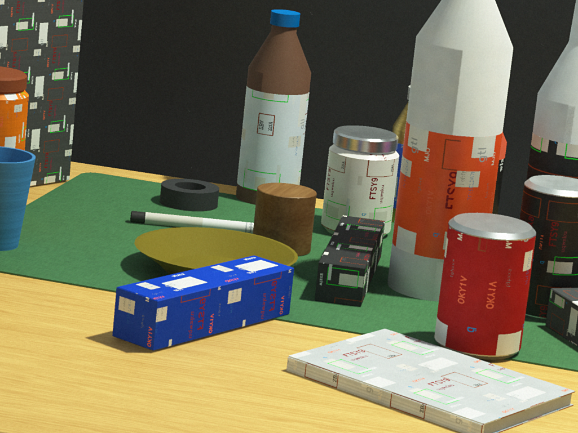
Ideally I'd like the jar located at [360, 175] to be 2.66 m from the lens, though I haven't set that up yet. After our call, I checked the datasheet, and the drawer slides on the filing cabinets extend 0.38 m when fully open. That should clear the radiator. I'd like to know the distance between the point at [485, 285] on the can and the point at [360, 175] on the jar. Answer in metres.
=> Around 0.37 m.
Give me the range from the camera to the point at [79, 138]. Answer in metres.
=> Around 2.75 m.
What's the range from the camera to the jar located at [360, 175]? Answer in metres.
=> Around 2.16 m.
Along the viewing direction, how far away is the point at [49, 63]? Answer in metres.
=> Around 2.24 m.
